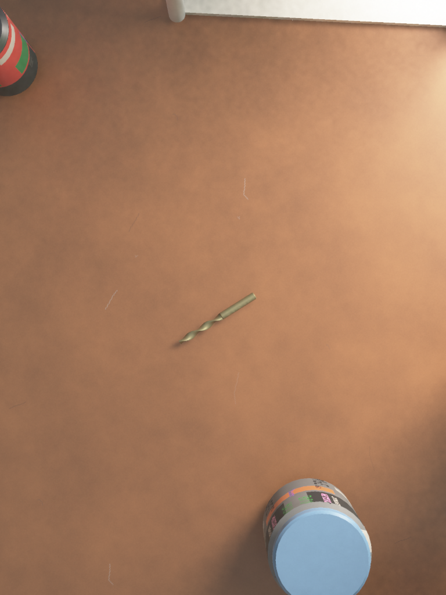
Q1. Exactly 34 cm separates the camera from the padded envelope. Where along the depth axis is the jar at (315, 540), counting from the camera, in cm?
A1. About 80.5 cm

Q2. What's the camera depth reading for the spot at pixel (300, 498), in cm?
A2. About 84.7 cm

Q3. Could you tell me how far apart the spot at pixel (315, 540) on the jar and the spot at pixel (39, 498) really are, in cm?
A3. About 26.2 cm

